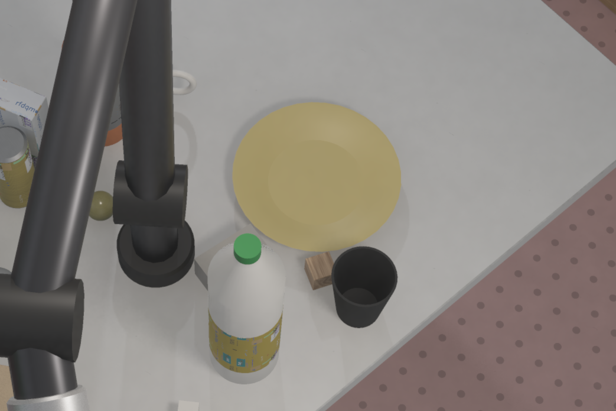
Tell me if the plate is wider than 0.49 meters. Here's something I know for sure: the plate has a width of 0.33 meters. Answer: No.
